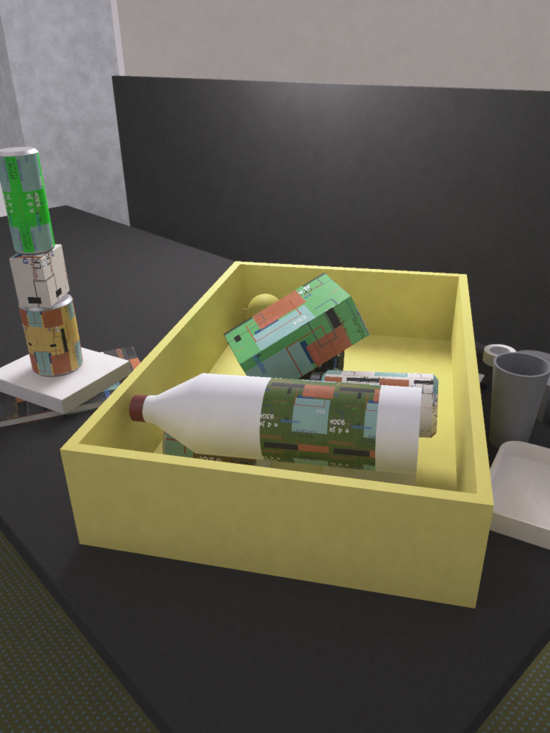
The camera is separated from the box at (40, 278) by 33.4 in.
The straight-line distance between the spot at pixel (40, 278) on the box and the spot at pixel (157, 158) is 51.4 in.
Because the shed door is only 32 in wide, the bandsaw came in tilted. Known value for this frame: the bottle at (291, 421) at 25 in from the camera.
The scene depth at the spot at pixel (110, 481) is 24.6 in.
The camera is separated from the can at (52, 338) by 36 in.
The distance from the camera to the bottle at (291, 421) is 25 in.
